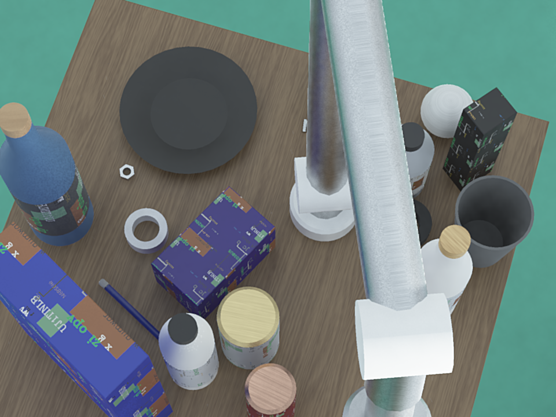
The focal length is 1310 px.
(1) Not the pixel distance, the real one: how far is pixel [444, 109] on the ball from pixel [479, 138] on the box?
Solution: around 132 millimeters
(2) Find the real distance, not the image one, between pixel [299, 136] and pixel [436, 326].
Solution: around 623 millimeters
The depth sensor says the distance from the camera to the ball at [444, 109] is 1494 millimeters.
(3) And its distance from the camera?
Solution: 1494 millimeters
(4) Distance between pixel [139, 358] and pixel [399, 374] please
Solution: around 284 millimeters
